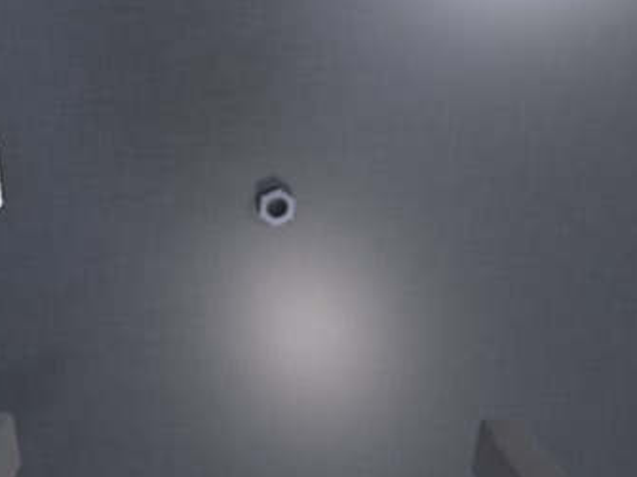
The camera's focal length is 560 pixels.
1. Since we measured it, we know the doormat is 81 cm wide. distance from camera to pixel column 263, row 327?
Roughly 29.7 cm
